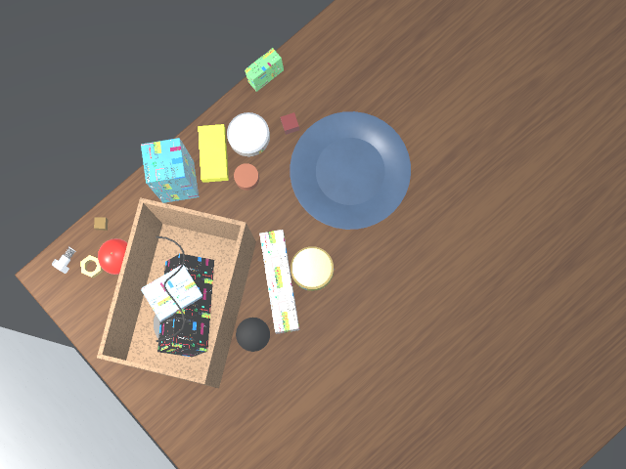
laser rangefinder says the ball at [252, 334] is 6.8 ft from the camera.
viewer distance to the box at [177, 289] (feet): 6.6
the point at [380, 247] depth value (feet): 7.1
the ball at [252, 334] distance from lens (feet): 6.8
